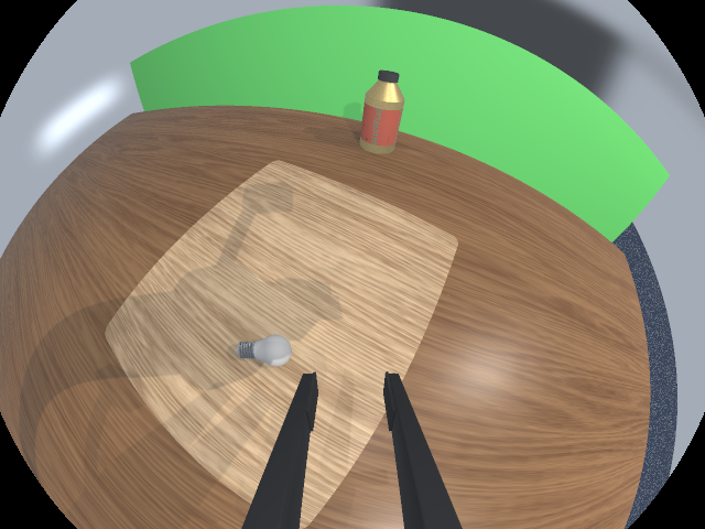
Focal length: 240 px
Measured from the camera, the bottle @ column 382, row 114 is 12 inches away.
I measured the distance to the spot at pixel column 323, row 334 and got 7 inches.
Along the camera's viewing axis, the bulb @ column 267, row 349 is 6 inches out.
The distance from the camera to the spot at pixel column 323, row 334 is 7 inches.
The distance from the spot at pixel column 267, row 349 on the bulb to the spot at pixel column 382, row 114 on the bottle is 12 inches.
